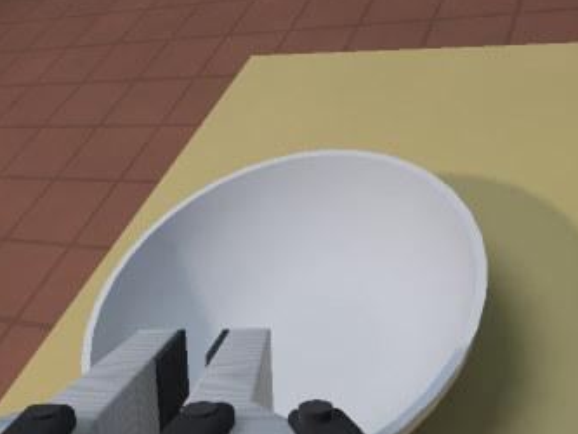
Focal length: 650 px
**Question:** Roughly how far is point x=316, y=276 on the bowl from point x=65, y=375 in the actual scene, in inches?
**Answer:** 4.4 in

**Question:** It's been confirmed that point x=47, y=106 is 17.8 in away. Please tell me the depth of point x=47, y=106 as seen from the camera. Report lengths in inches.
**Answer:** 17.8 in

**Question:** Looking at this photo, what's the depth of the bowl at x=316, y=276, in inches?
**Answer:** 10.1 in

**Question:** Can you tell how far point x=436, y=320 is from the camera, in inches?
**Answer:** 8.3 in

